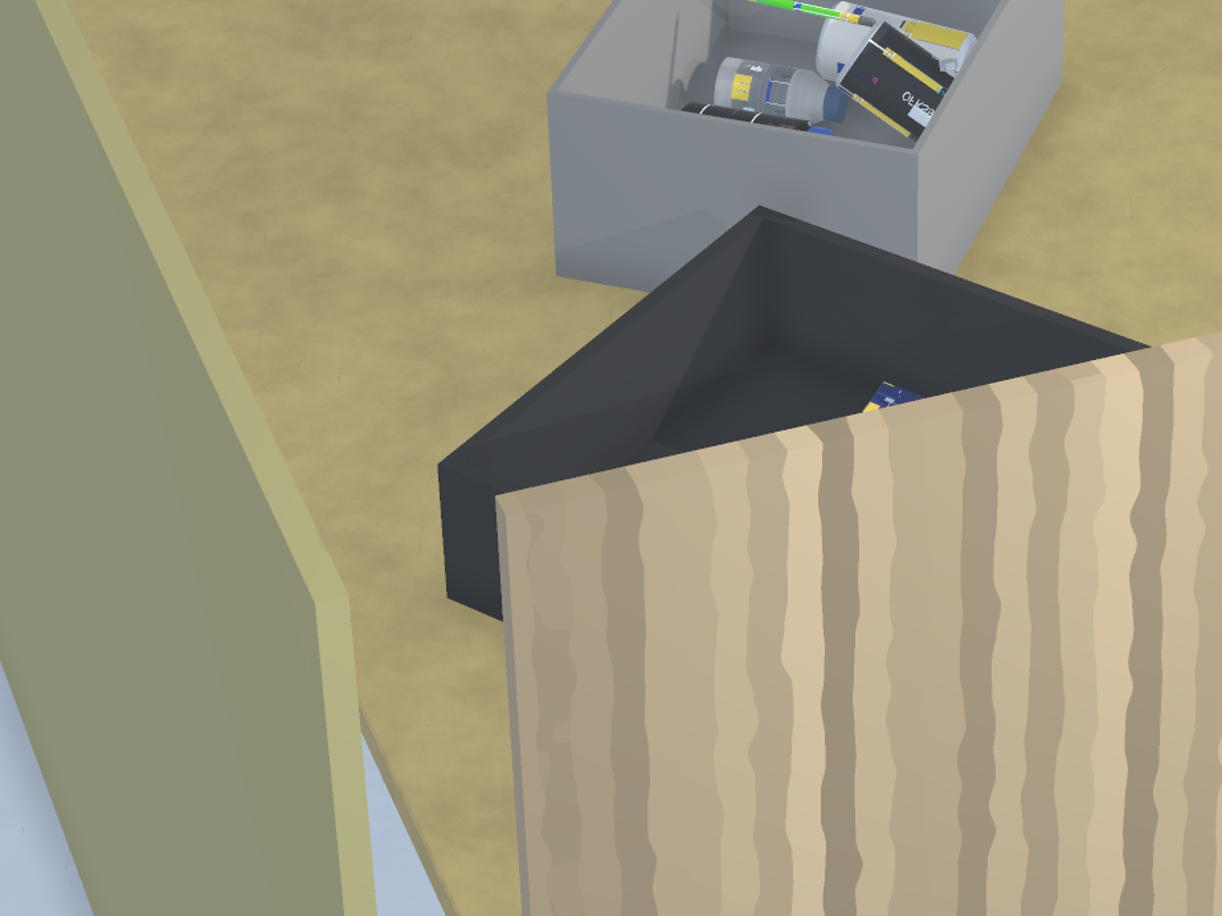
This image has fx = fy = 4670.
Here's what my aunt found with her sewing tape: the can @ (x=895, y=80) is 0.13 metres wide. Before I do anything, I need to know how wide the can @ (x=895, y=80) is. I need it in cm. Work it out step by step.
Actual size ≈ 13.0 cm (as stated)
Answer: 13.0 cm
